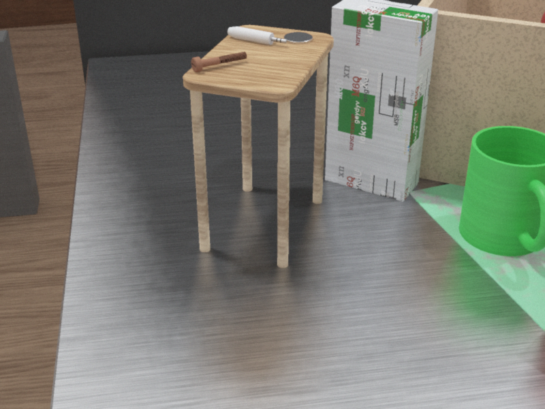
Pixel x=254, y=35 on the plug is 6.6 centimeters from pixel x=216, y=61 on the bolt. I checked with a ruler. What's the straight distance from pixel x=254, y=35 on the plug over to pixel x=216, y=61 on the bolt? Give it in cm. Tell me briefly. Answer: The answer is 6.6 centimeters.
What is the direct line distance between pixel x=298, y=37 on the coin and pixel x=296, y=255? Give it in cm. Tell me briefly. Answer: It comes to 19.6 centimeters.
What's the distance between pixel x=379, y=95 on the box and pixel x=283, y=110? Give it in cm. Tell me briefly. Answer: 16.4 centimeters
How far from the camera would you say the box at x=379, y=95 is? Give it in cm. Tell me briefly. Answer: 73.8 centimeters.
